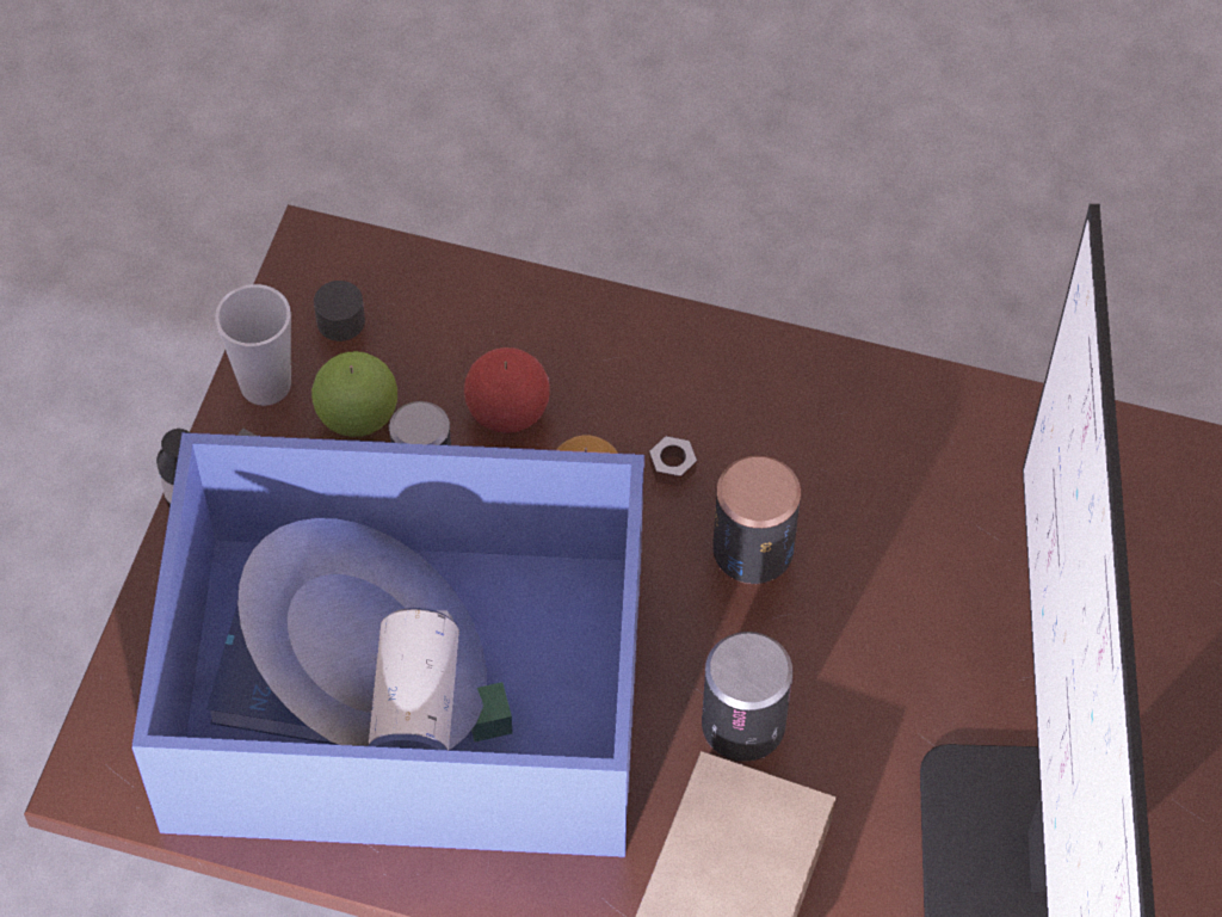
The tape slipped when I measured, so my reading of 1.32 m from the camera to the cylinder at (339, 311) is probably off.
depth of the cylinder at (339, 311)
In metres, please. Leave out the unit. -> 2.62
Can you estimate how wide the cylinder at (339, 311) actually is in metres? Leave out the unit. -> 0.05
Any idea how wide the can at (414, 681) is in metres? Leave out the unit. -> 0.06
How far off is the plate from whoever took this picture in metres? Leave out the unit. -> 2.37
